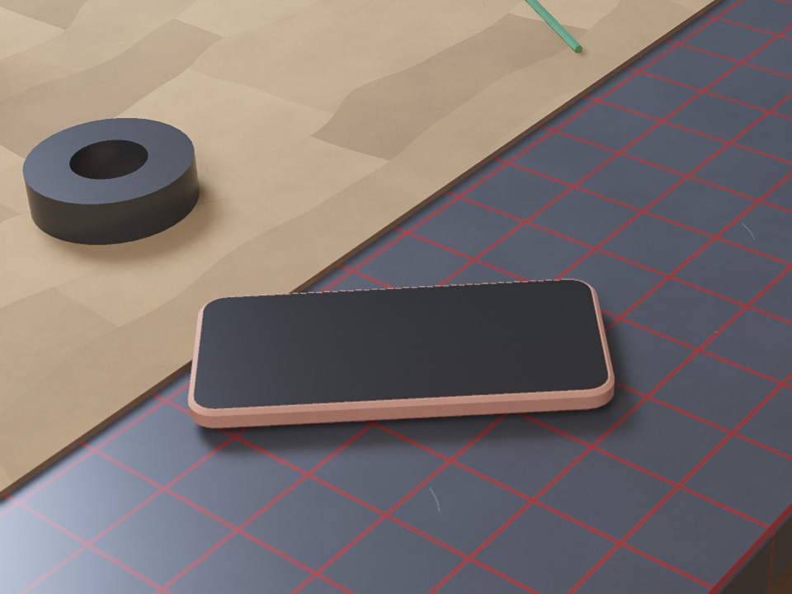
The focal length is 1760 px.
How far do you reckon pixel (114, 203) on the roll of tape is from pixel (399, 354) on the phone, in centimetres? 14.4cm
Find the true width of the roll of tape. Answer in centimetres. 6.8cm
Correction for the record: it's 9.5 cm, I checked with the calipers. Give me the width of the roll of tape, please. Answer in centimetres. 9.5cm
